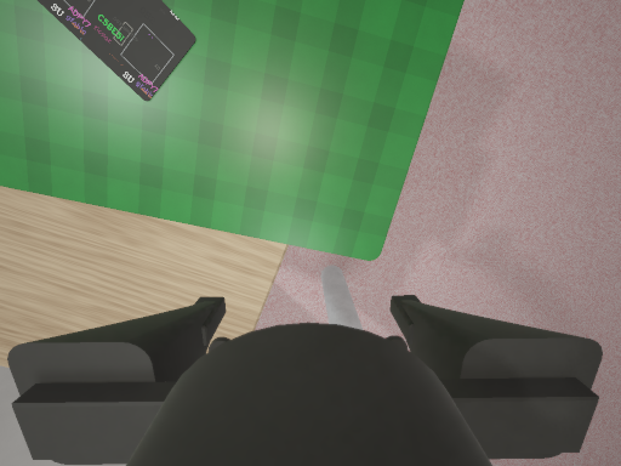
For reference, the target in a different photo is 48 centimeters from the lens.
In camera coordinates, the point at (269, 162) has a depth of 19.1 centimeters.
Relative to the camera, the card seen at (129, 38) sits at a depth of 16.5 centimeters.
